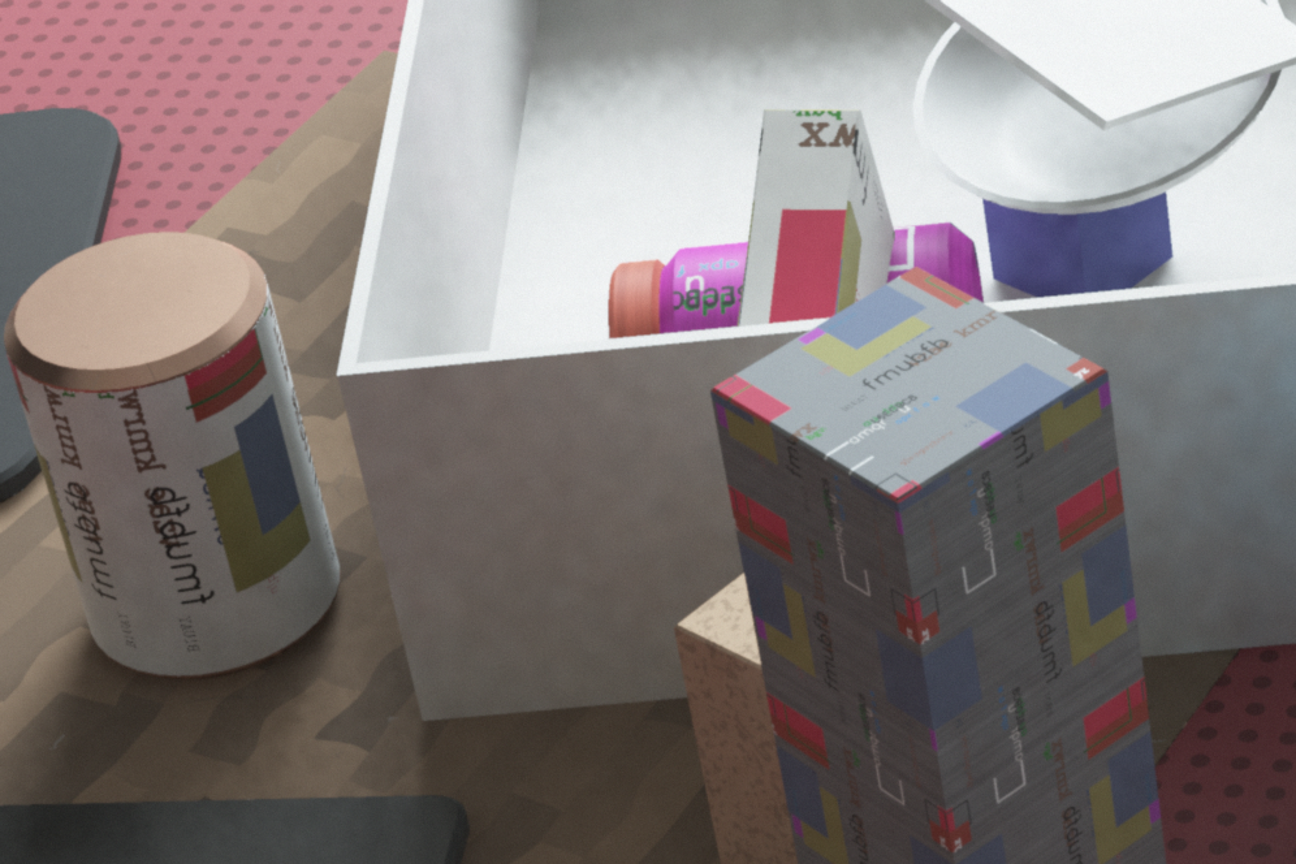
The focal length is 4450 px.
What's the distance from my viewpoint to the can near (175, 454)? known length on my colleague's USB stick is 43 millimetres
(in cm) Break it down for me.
True span ≈ 12.7 cm
Opposite edges: (114, 239), (238, 672)
Span in pixels = √((238 - 114)² + (672 - 239)²) = 450 px
Depth = focal length × true span / span in pixels = 4450 × 12.7 / 450 = 125.6 cm
